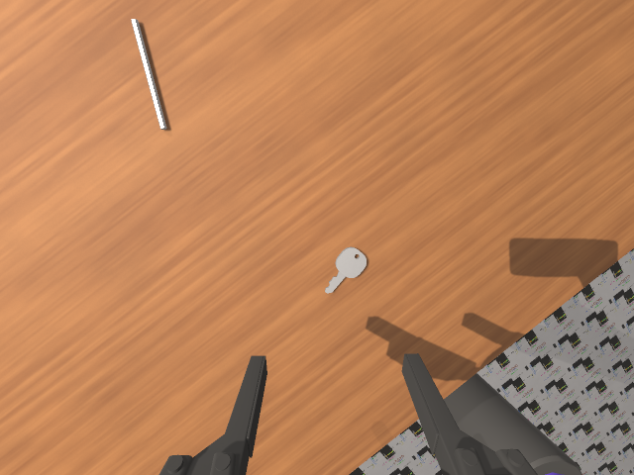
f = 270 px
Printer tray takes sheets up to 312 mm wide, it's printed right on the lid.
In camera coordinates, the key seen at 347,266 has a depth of 219 mm.
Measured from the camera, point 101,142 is 183 mm away.
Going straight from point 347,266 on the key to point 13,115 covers 243 mm.
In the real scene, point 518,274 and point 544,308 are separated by 47 mm, point to point.
